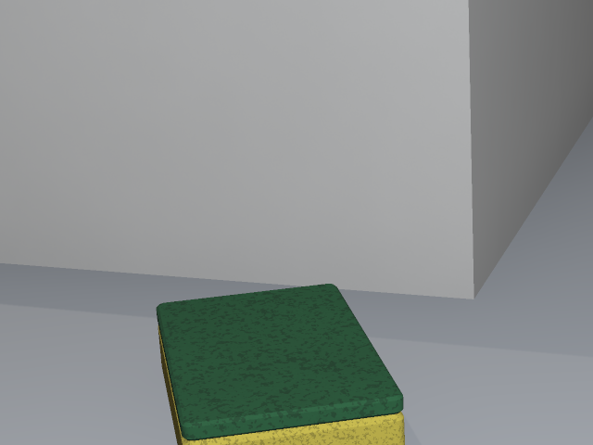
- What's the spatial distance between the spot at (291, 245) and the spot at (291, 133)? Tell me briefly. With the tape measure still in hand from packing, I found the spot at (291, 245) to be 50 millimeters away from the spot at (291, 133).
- The straight-line distance between the spot at (291, 245) and the spot at (291, 133) is 50 millimeters.
